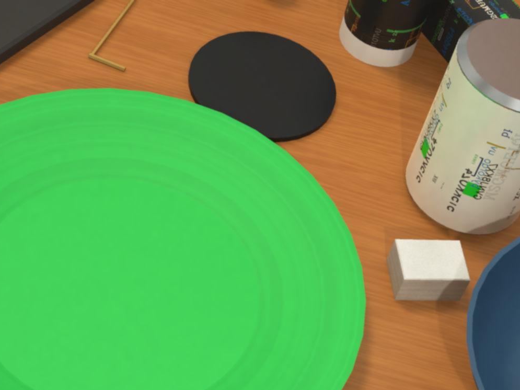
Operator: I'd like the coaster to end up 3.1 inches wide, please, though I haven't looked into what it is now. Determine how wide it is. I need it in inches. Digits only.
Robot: 3.7
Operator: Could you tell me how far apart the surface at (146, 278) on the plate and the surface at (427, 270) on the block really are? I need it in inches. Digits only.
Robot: 6
